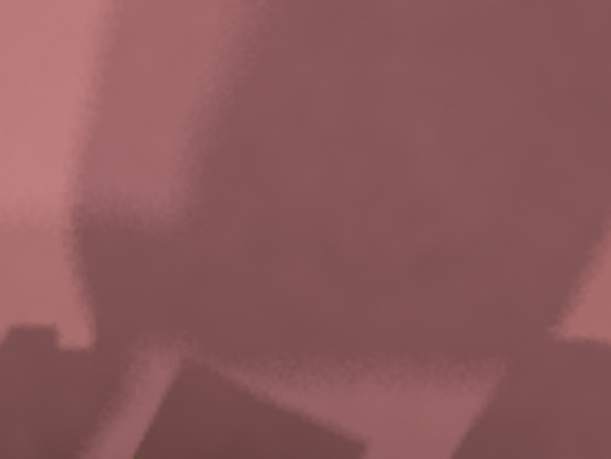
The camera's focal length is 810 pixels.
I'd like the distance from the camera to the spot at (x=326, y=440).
0.143 meters
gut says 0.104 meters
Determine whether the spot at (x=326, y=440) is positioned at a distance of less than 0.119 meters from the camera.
No
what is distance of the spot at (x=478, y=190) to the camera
0.137 meters
